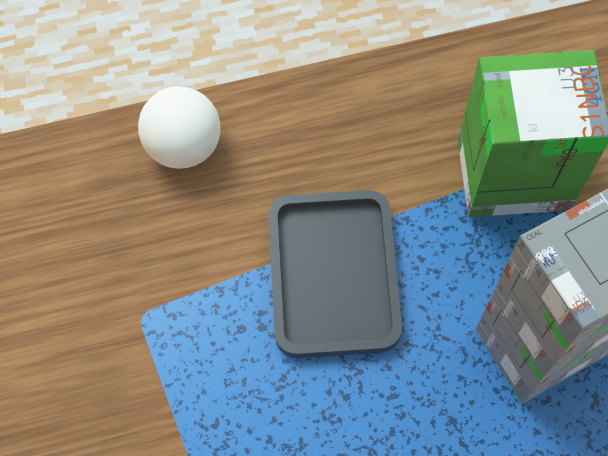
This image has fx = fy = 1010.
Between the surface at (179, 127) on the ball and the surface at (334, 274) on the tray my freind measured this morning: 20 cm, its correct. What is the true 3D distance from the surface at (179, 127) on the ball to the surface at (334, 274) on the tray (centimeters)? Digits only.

20

